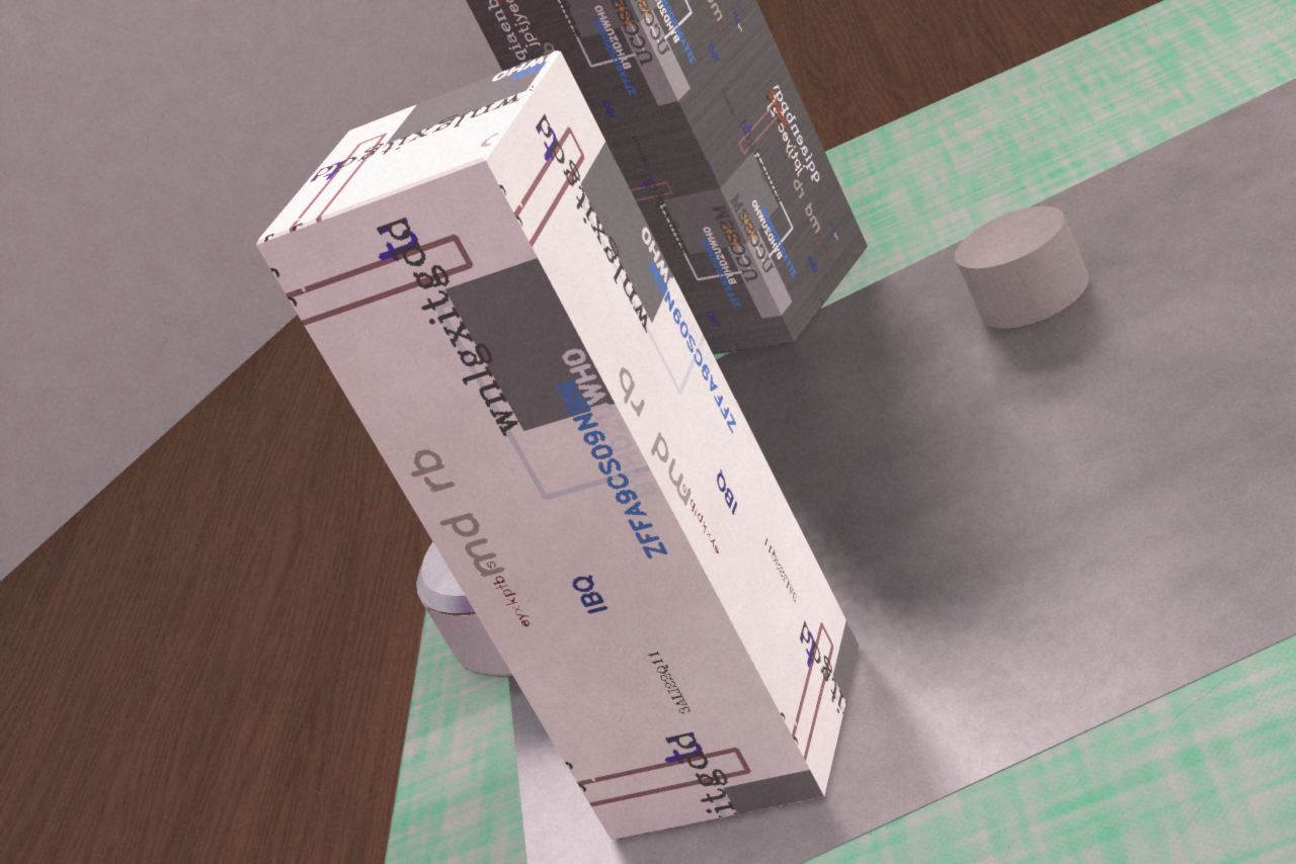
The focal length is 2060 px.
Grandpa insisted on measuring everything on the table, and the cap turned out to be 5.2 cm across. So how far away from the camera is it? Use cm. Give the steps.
True span = 5.2 cm, as given
Opposite edges: (968, 290), (1075, 245)
Span in pixels = √((1075 - 968)² + (290 - 245)²) = 116 px
Depth = focal length · true span / span in pixels = 2060 · 5.2 / 116 = 92.3 cm
